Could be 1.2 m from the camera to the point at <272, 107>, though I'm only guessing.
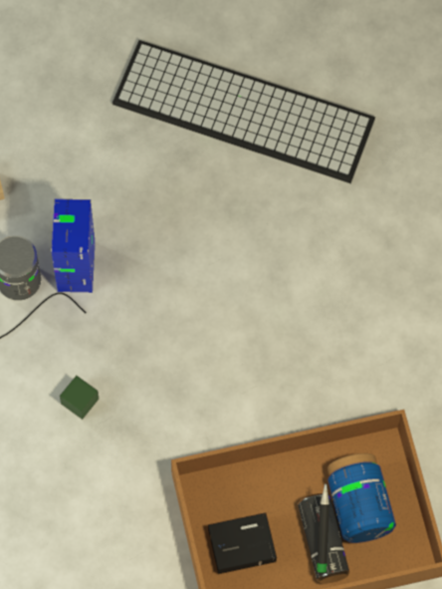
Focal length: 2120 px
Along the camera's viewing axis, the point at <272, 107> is 3.6 m out.
